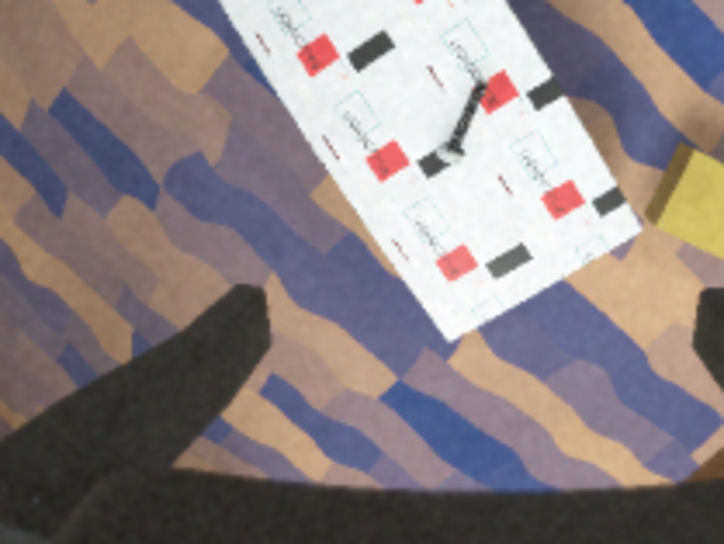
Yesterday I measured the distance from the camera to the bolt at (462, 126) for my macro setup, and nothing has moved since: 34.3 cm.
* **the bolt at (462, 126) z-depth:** 34.3 cm
